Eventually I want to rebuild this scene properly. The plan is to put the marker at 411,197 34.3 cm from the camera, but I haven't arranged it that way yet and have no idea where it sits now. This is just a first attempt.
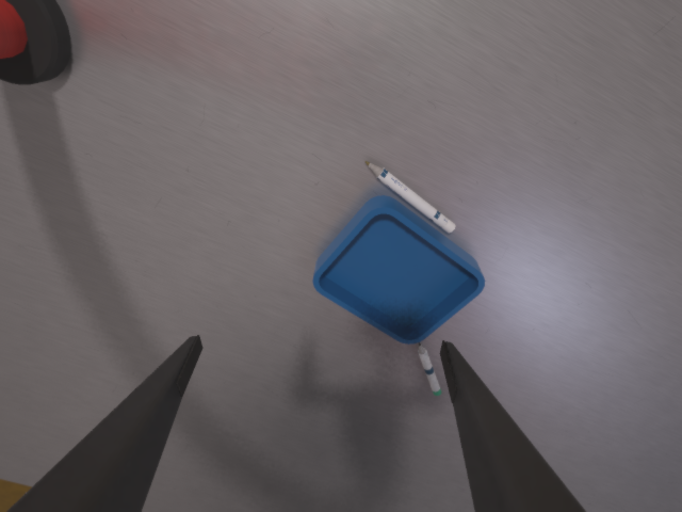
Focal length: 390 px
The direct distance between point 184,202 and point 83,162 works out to 10.3 cm.
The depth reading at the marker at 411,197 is 38.4 cm.
